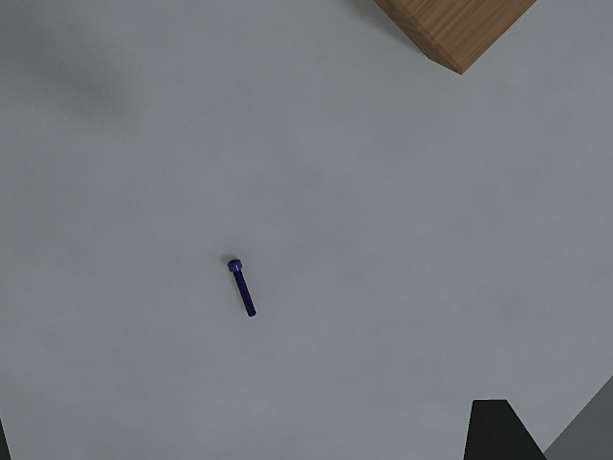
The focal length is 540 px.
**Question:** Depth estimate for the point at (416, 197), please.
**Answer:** 23.7 cm

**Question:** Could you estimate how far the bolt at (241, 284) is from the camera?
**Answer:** 24.4 cm

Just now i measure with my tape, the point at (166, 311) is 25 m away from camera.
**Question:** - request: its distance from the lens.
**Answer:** I think there's been a mix-up: it looks like 25.3 cm, not 25 m.

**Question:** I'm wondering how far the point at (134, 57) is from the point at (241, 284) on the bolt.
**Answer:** 10.5 cm

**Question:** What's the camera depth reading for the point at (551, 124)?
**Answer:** 22.8 cm

